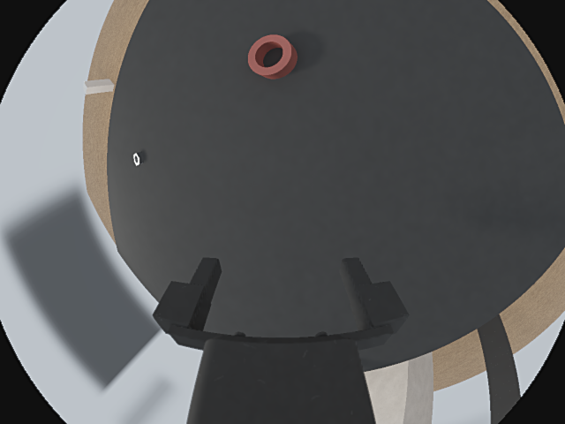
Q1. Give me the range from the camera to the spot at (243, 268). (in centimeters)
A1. 31.8 centimetres.

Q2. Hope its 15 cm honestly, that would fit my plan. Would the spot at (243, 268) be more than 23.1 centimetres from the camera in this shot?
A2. Yes.

